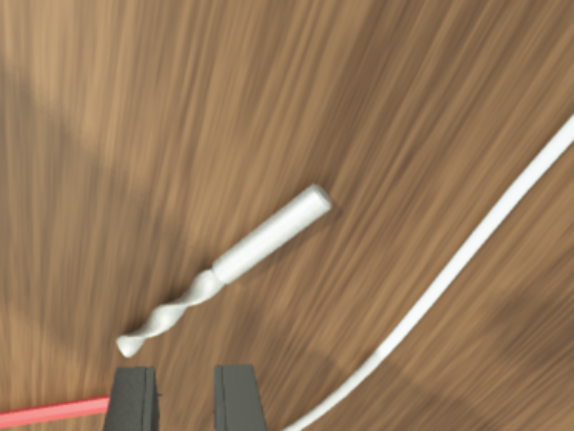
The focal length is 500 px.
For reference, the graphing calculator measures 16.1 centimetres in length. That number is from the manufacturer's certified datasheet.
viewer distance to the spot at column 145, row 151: 18.2 centimetres
